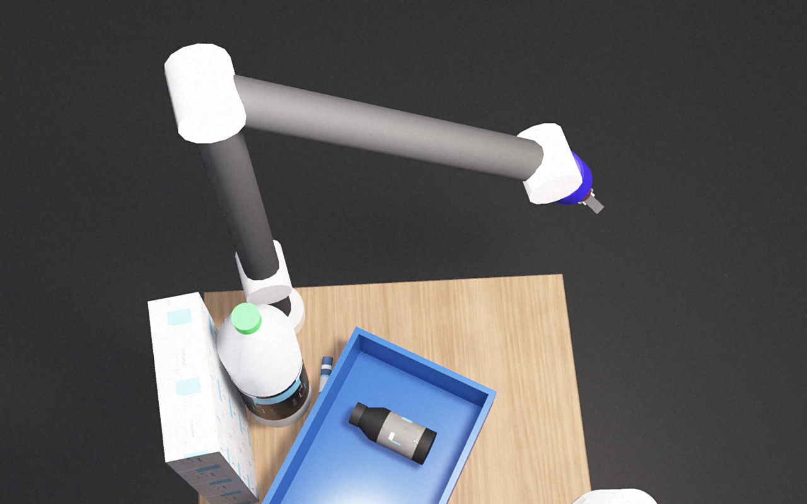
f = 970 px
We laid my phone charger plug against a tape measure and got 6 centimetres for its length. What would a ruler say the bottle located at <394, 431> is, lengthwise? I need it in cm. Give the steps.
Depth ≈ 123.7 cm
Endpoints: (352, 411), (430, 449)
Apparent size = √((430 - 352)² + (449 - 411)²) = 87 px
True size = depth · apparent size / focal length = 123.7 · 87 / 970 = 11.1 cm
